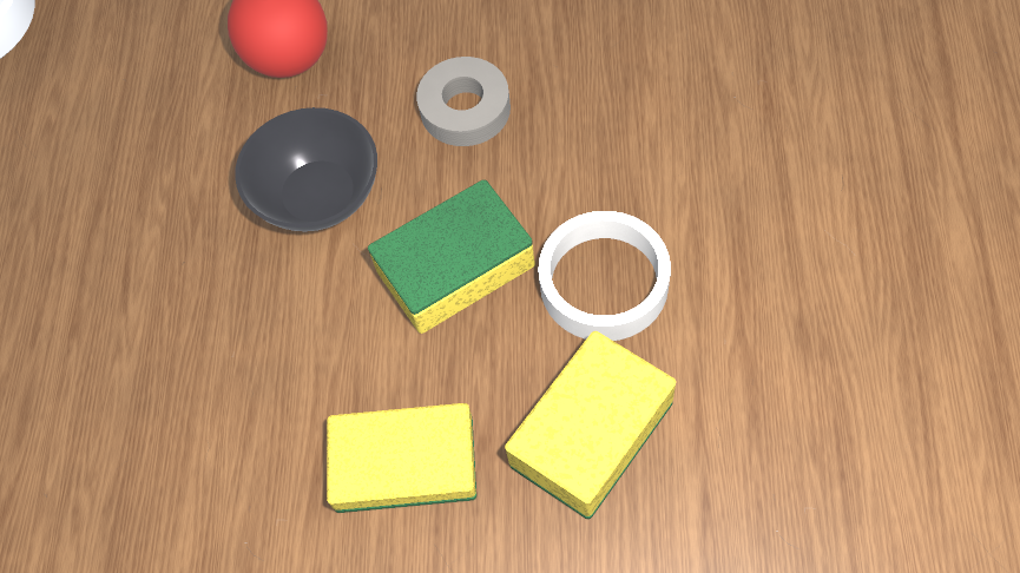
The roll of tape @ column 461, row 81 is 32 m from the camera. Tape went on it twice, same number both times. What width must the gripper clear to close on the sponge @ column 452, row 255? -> 2.8 inches
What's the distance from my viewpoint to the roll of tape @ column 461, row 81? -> Roughly 32.2 inches. The 32 m figure must have the wrong number or unit.
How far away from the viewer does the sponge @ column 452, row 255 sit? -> 28.7 inches
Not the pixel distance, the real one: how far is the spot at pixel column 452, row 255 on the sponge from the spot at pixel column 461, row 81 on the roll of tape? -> 6.7 inches
